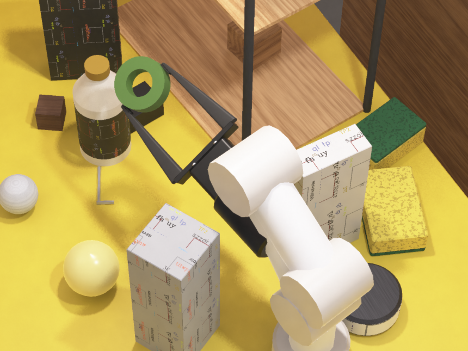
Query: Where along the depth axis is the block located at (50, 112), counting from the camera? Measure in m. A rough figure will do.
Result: It's roughly 1.8m from the lens.
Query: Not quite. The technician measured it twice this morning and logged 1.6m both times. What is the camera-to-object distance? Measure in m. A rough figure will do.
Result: 1.6m.
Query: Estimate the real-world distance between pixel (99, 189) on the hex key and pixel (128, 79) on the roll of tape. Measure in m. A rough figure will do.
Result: Straight line: 0.2m.
